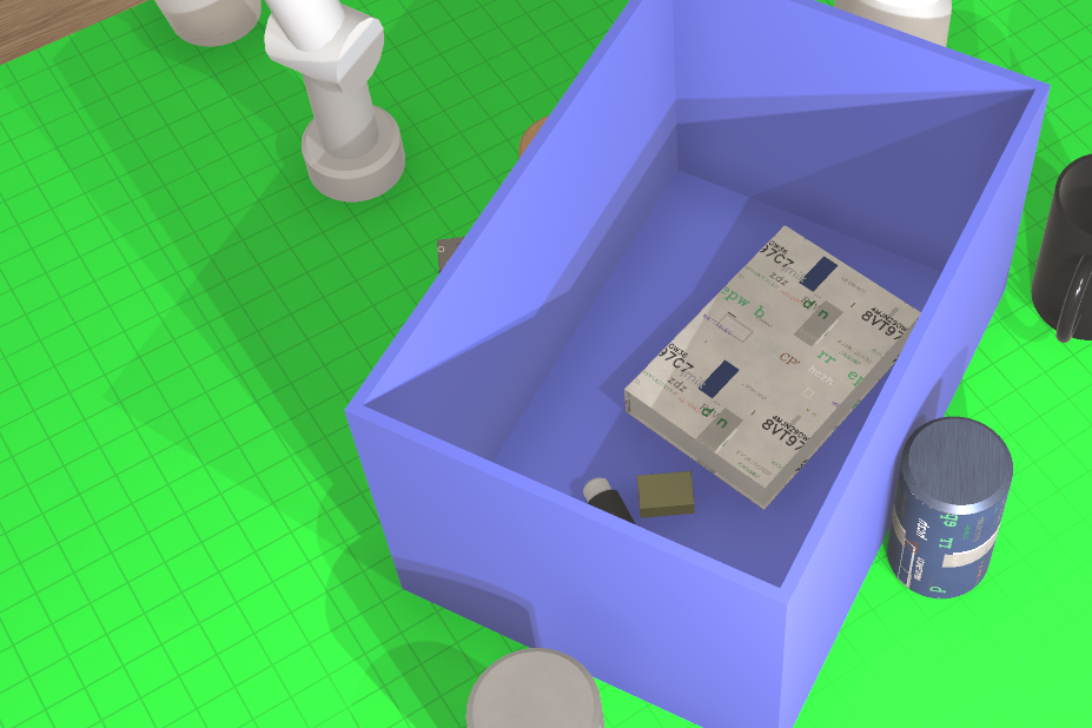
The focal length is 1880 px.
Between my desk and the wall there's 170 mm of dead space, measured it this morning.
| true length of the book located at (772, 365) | 174 mm |
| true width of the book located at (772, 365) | 122 mm |
